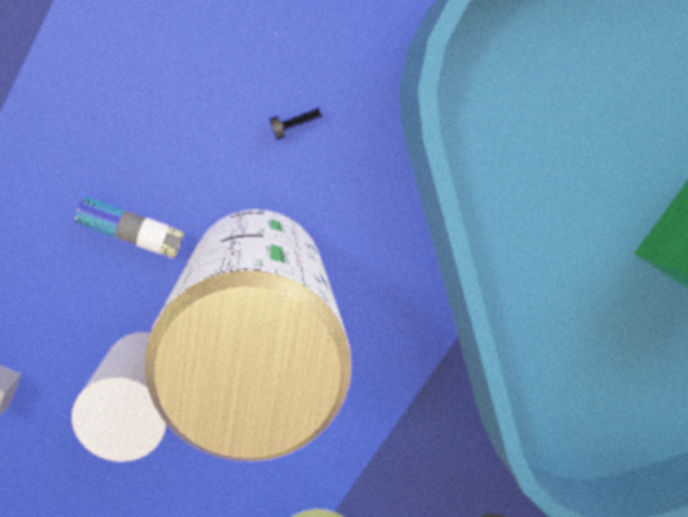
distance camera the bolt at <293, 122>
The depth is 27.4 cm.
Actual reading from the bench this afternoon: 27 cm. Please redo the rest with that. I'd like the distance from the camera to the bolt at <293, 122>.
It's 27 cm, as stated.
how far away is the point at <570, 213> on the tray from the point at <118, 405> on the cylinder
Straight line: 23.5 cm.
